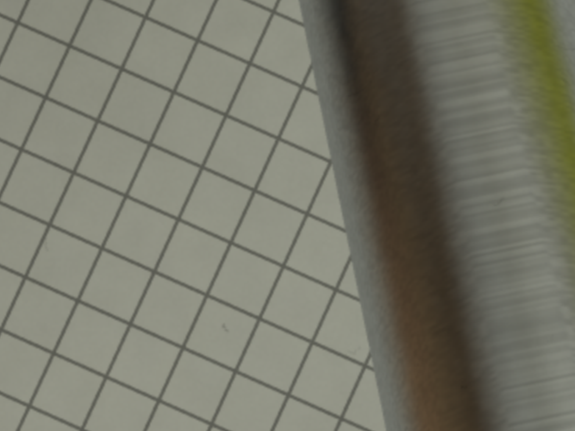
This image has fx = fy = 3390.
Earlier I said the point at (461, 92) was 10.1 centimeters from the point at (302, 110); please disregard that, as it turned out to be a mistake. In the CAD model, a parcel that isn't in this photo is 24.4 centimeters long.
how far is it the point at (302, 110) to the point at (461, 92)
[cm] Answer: 19.7
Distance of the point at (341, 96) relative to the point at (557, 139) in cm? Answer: 3.4
